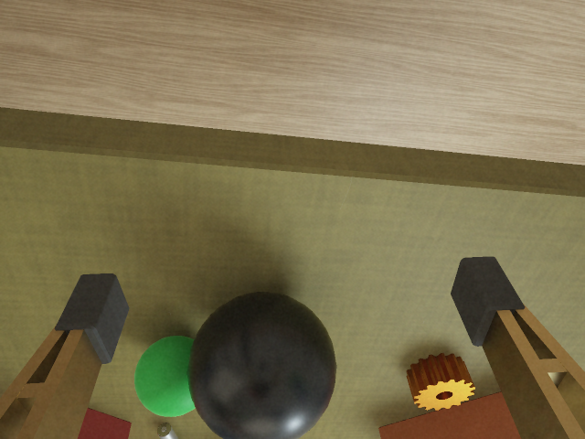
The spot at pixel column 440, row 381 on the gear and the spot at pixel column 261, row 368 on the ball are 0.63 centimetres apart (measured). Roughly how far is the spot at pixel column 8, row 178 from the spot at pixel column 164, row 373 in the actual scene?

about 11.8 centimetres

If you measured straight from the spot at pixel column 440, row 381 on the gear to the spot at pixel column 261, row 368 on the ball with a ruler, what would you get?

Roughly 14.7 centimetres. The 0.63 centimetres figure must have the wrong number or unit.

